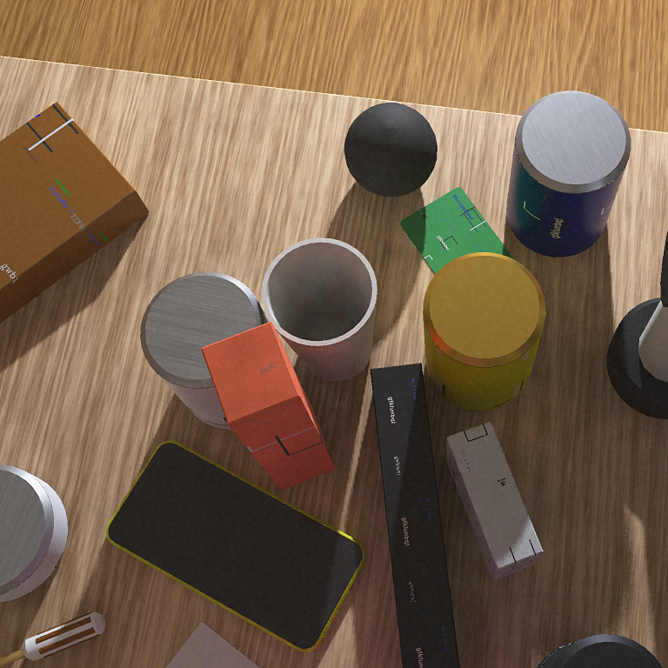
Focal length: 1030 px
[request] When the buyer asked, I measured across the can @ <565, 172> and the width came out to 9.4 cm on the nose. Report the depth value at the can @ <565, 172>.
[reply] 85.4 cm
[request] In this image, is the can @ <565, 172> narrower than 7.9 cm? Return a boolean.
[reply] false
